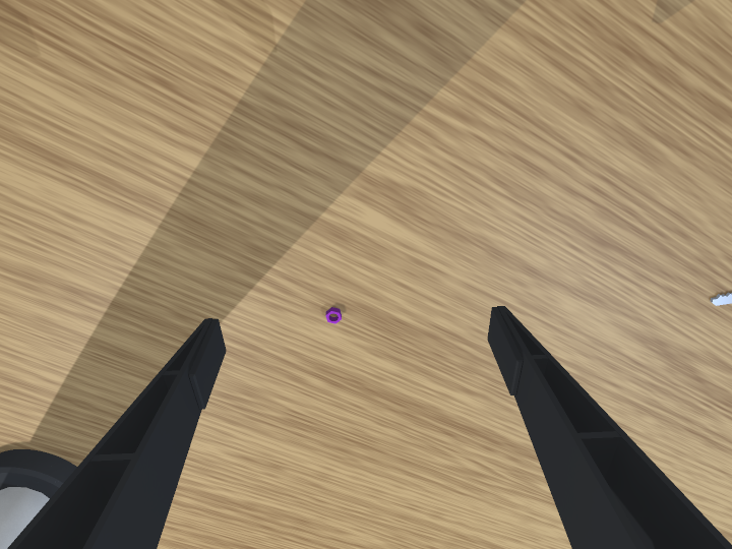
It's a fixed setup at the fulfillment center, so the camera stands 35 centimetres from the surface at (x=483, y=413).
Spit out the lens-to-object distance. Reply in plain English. Depth: 35 centimetres.
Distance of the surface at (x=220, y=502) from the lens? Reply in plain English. 40.3 centimetres.
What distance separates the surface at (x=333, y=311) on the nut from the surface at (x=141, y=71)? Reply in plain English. Straight line: 17.2 centimetres.
